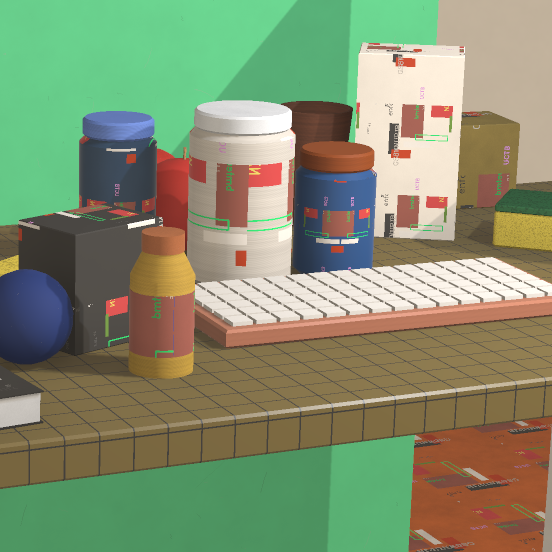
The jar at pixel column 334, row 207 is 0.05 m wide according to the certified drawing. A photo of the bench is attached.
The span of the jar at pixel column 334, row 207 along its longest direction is 0.08 m.
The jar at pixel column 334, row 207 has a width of 0.05 m.
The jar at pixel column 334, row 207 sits 1.35 m from the camera.
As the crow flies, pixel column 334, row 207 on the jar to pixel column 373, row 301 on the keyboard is 0.1 m.
